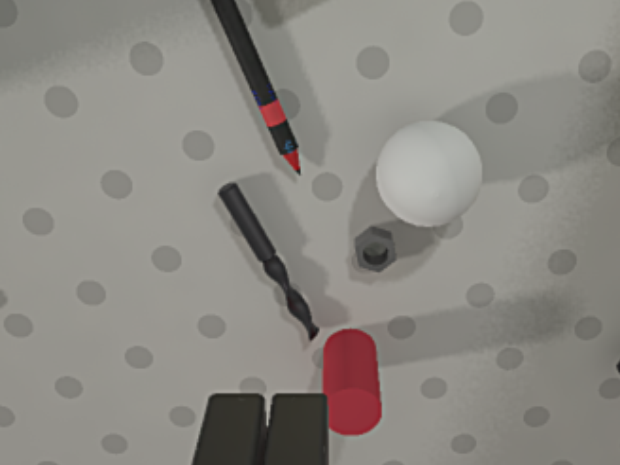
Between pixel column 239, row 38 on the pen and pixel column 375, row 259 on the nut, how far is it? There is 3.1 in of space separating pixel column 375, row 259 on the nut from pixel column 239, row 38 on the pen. 3.1 in, going by the figure you gave.
